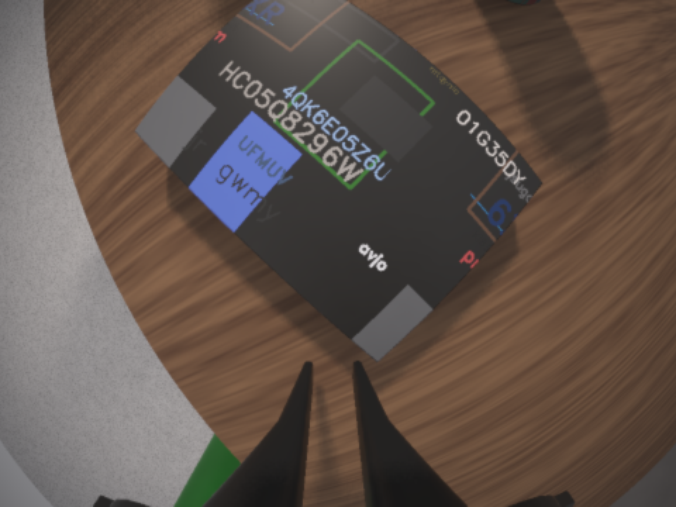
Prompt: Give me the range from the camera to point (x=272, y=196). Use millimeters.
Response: 119

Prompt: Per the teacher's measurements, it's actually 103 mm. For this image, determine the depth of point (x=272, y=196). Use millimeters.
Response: 103

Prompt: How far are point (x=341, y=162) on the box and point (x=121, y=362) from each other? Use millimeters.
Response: 1216

